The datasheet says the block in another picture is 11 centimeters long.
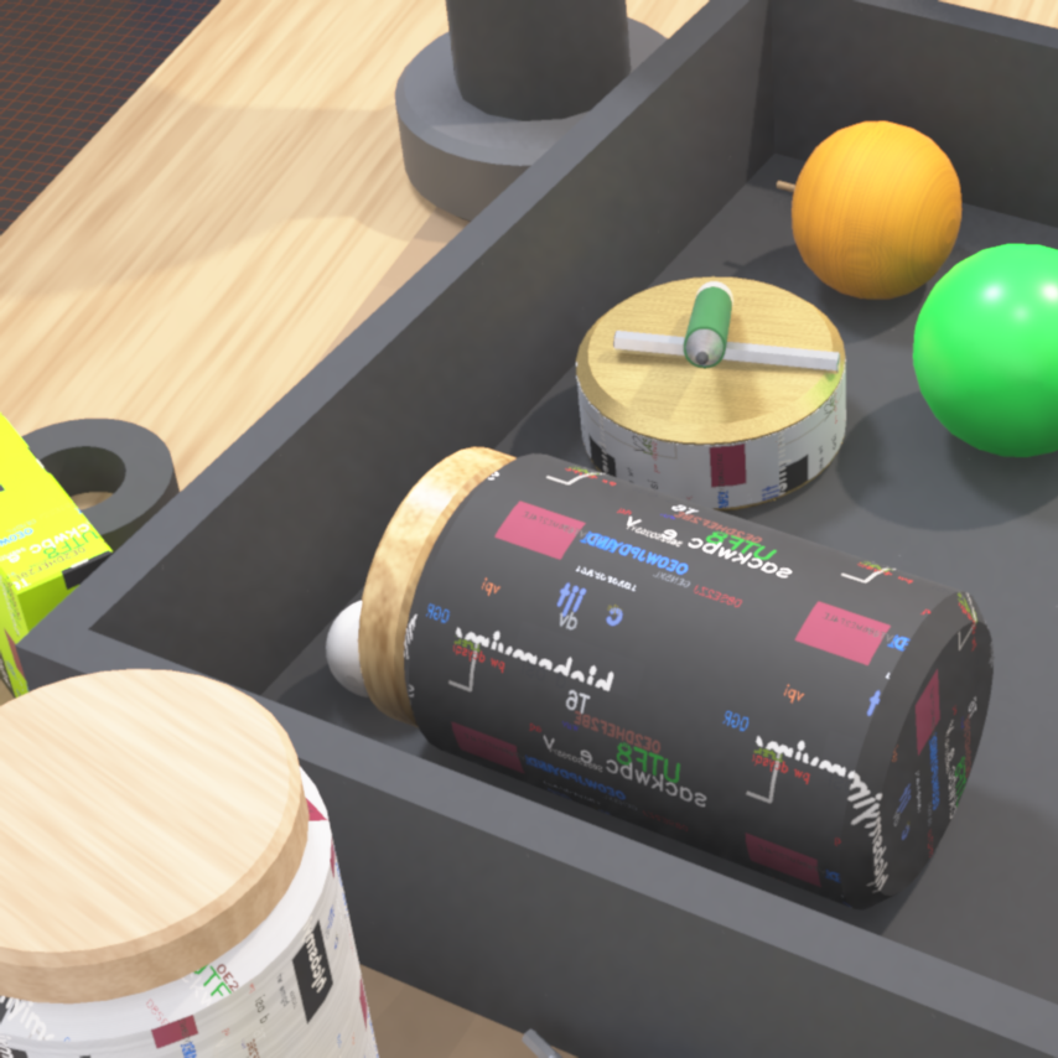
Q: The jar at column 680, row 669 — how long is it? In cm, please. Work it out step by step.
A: Distance from the camera ≈ 64.1 cm
Edge pixels: (369, 570), (970, 770)
Size in pixels = √((970 - 369)² + (770 - 570)²) = 633 px
Focal length ≈ 2440 px
Actual size = distance from the camera · size in pixels / focal length = 64.1 · 633 / 2440 = 16.6 cm
